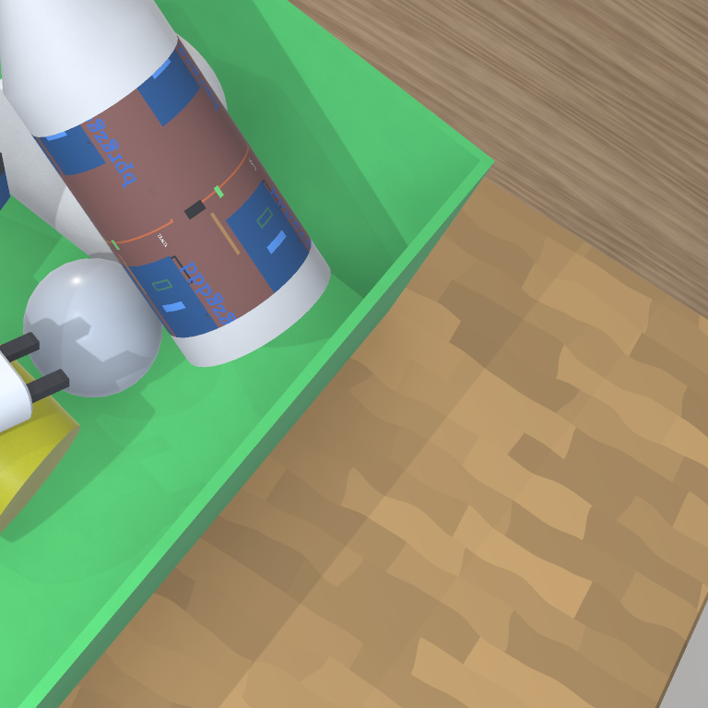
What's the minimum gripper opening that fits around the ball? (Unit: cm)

5.2

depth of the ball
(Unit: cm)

111.7

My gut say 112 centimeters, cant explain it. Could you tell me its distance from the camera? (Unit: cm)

111.7

